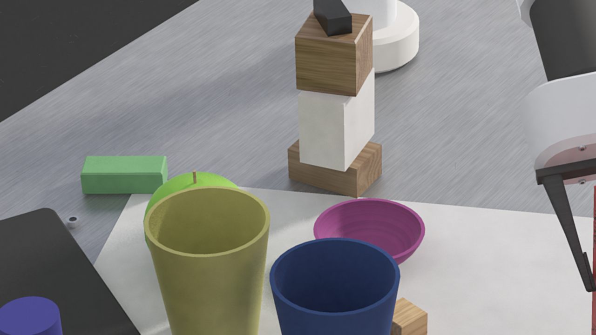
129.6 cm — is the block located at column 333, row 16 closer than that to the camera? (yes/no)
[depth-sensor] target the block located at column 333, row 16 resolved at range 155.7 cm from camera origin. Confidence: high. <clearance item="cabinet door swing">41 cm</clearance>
No.
